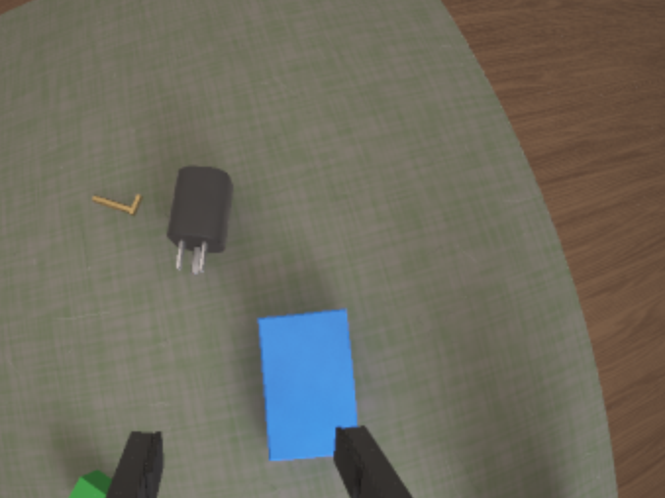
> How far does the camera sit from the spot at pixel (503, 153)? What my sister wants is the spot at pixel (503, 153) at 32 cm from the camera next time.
Maybe 29.4 cm.
